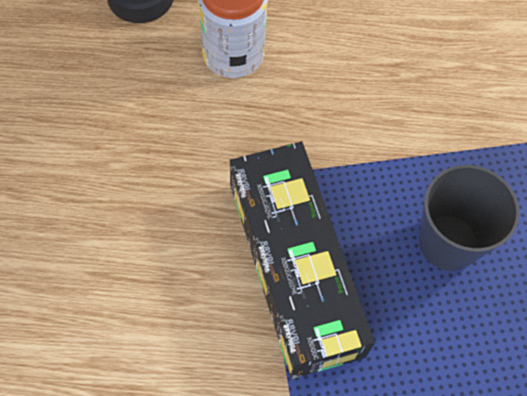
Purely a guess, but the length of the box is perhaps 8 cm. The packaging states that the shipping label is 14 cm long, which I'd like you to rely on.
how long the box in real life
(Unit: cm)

22 centimetres.

